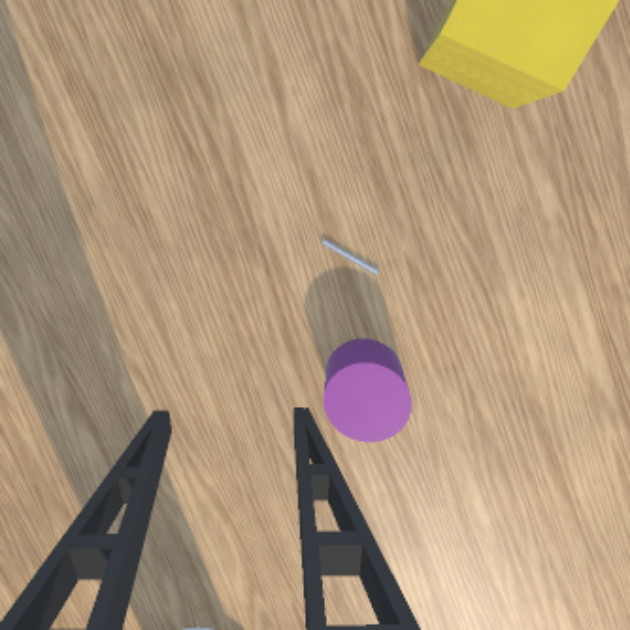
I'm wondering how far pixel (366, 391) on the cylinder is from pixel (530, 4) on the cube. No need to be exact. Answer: That's roughly 0.18 m.
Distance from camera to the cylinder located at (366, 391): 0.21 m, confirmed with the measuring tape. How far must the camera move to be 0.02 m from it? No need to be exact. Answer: That would be 0.19 m.
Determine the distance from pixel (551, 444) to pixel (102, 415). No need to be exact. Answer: I get 0.24 m.
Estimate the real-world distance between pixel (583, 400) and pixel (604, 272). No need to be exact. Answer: Straight line: 0.06 m.
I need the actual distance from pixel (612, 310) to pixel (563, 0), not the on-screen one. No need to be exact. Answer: 0.14 m
